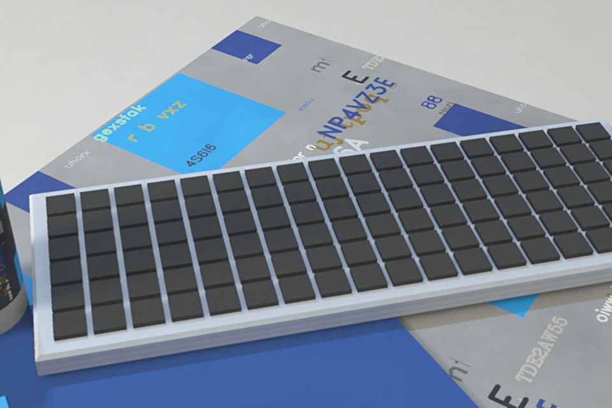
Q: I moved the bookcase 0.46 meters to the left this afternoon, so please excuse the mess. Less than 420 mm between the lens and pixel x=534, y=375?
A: nope
